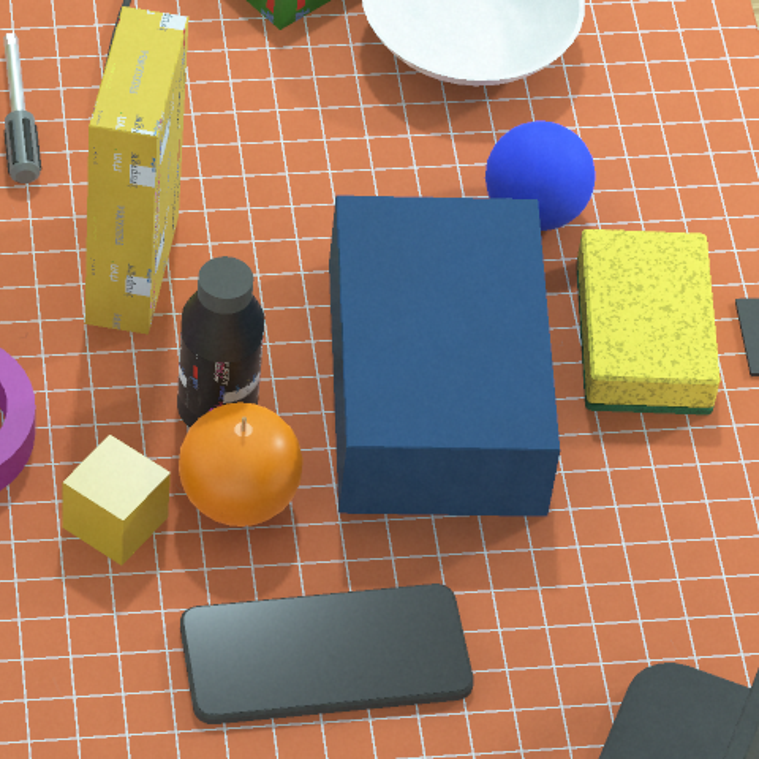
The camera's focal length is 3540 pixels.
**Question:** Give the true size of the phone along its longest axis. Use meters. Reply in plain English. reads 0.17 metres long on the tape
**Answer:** You said it's 0.17 metres.

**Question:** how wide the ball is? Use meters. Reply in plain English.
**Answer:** 0.07 metres

